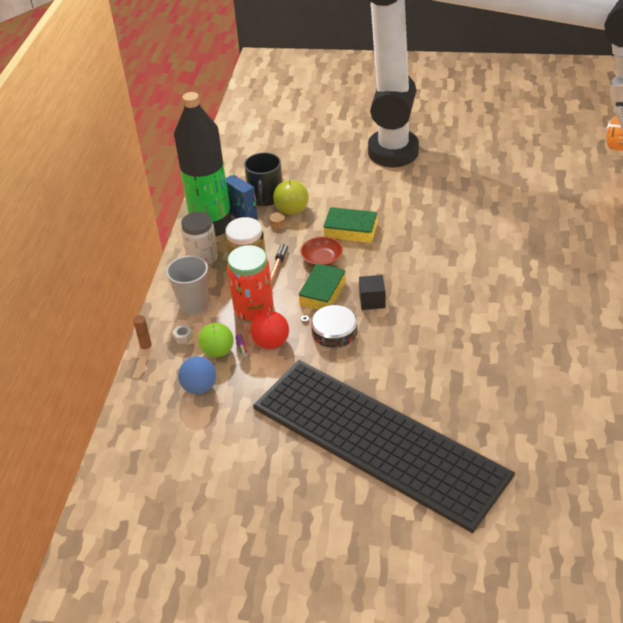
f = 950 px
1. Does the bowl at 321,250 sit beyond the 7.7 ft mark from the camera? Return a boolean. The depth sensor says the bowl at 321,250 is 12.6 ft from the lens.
True
